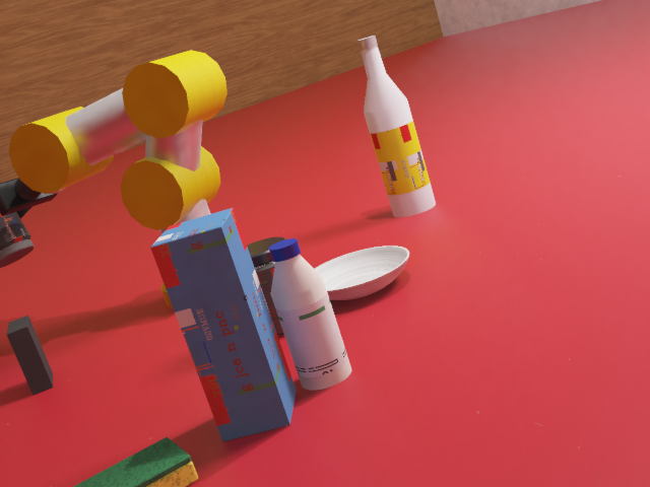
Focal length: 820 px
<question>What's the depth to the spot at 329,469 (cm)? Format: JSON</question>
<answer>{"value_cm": 68.7}</answer>
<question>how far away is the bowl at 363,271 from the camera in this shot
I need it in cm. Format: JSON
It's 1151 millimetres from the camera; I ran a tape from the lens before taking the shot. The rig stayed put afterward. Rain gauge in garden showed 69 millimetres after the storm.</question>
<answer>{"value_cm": 115.1}</answer>
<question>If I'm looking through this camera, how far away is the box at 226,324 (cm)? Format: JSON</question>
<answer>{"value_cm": 75.9}</answer>
